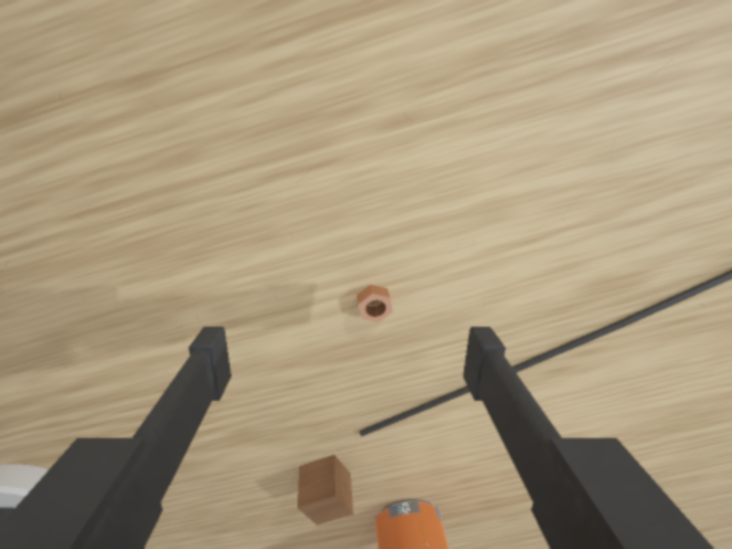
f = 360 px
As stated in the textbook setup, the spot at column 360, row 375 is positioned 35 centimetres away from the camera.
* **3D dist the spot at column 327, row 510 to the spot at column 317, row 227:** 32 centimetres.
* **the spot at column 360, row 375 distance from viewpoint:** 35 centimetres.
